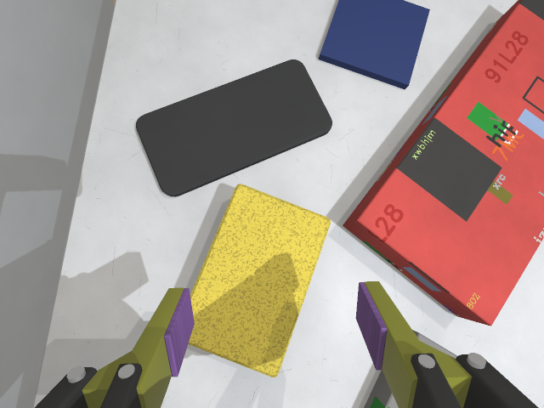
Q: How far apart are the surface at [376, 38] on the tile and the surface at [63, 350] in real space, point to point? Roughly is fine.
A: Approximately 0.35 meters.
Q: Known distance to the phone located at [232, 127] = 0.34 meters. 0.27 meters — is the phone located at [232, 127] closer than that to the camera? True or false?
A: False.
